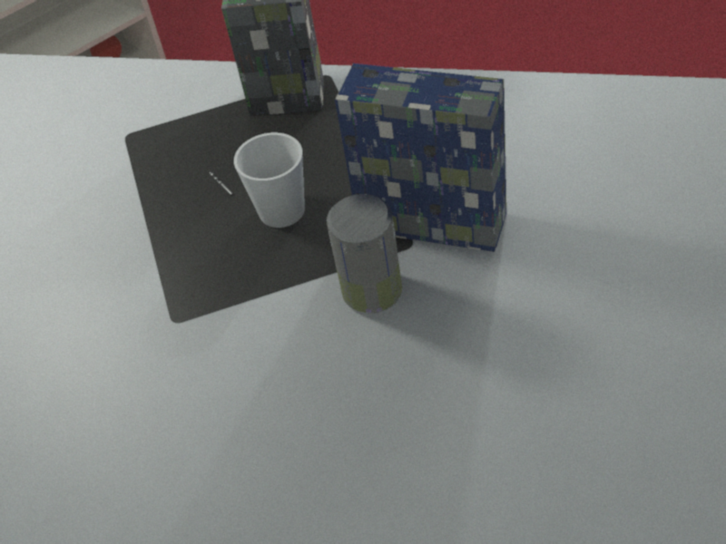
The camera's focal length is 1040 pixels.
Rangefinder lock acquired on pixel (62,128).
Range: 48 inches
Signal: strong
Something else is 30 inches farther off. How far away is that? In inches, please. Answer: That would be 78 inches.
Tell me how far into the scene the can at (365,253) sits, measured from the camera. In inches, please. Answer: That's 36 inches.
